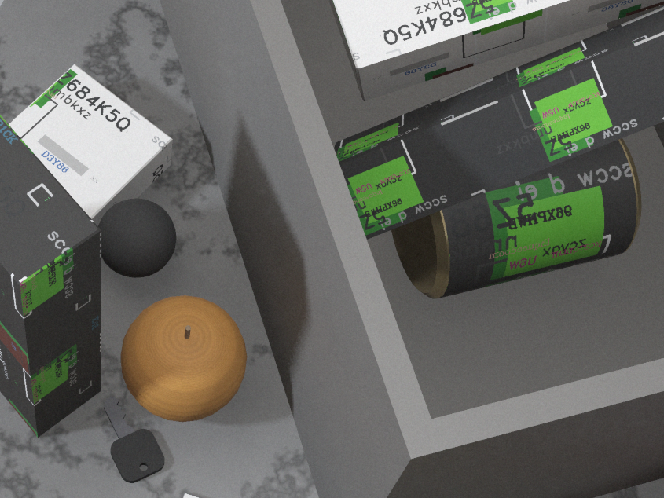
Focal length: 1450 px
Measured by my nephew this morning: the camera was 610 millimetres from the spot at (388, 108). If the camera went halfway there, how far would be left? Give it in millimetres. That would be 305 millimetres.
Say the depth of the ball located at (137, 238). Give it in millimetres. The depth is 537 millimetres.
